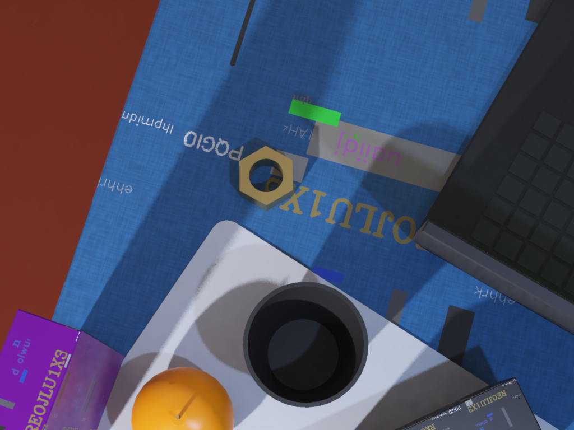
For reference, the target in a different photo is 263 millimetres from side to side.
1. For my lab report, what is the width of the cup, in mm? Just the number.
80
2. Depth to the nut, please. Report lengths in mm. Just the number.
806
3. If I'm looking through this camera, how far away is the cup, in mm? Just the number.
789
